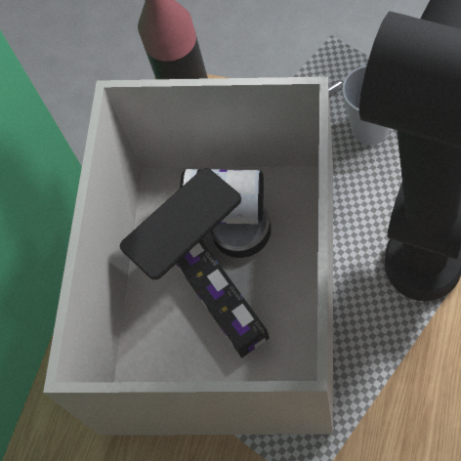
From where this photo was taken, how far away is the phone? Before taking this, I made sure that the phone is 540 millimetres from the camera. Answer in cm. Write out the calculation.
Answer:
Distance from the camera ≈ 54.0 cm (given)
Answer: 54.0 cm
